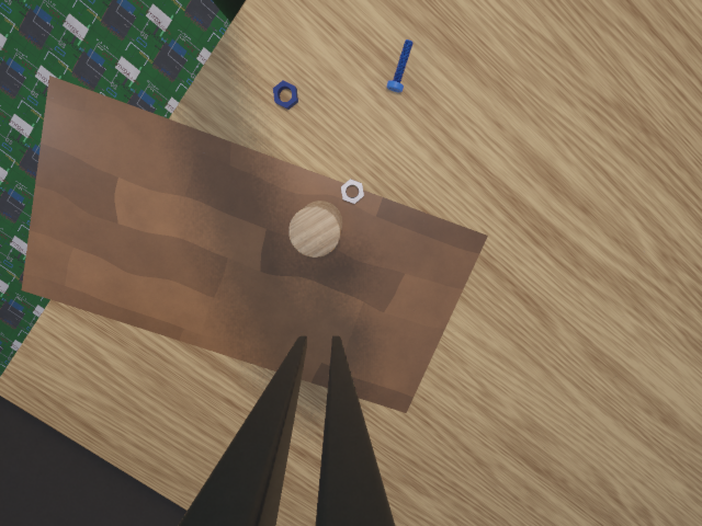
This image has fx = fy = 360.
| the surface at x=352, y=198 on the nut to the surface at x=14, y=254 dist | 1543 millimetres. |
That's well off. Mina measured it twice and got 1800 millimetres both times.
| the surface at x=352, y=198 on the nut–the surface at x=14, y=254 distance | 1800 millimetres. |
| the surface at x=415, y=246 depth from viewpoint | 544 millimetres. |
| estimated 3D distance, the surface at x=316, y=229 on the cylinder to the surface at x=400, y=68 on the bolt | 239 millimetres. |
